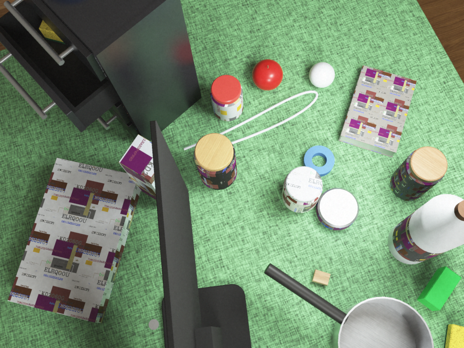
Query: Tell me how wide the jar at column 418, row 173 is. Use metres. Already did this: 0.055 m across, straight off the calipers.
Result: 0.055 m
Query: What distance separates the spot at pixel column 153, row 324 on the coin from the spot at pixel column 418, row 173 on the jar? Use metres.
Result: about 0.469 m
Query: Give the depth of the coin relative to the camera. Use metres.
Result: about 0.834 m
